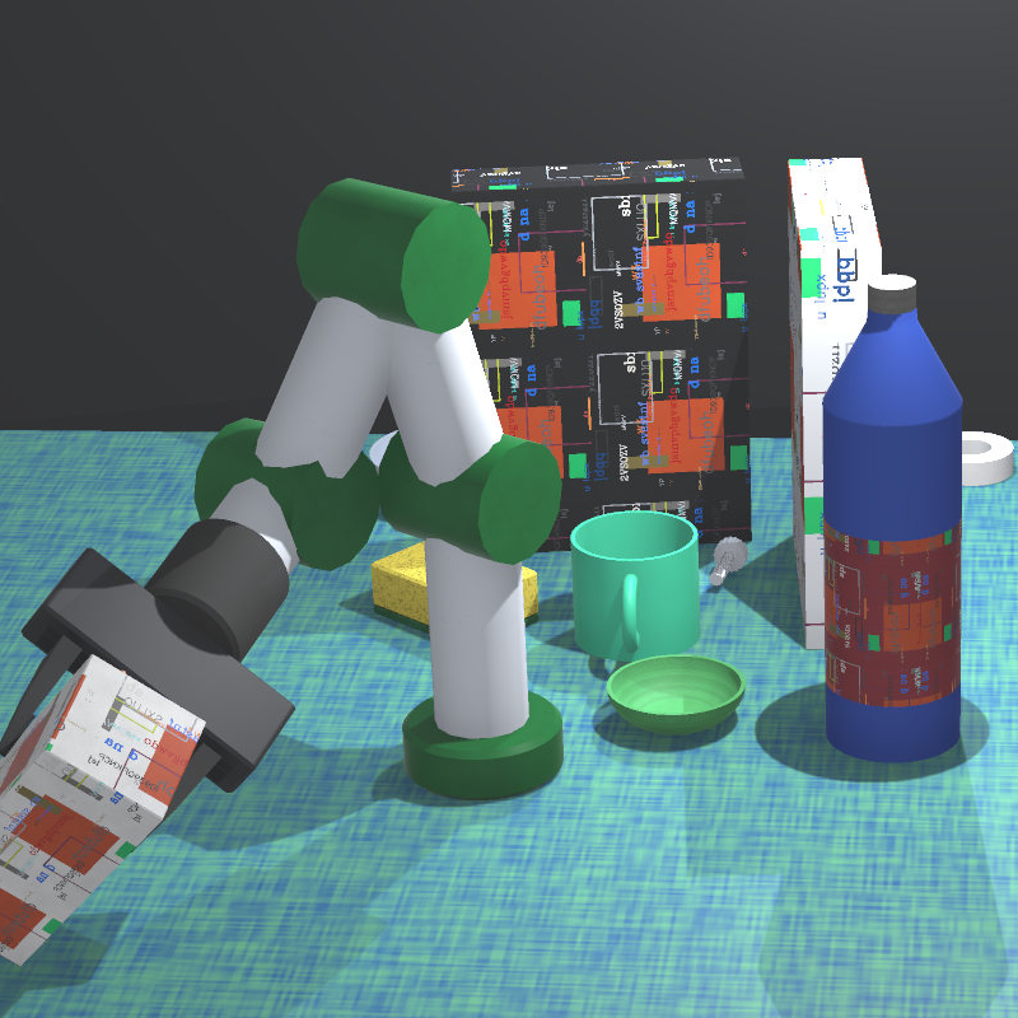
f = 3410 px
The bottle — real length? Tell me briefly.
Roughly 0.32 m at its longest.
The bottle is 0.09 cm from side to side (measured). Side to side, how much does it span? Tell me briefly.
That 0.09 cm doesn't fit this picture. I'd estimate 0.09 m.
